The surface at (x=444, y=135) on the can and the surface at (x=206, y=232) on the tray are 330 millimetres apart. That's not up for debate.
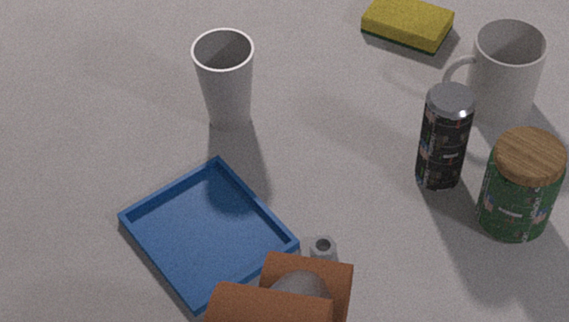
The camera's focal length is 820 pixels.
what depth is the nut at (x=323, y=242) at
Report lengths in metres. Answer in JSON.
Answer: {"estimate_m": 1.053}
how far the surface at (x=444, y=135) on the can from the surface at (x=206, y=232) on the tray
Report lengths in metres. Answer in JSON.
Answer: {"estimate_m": 0.33}
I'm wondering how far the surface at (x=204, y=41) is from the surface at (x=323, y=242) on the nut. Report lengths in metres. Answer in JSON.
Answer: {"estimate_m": 0.32}
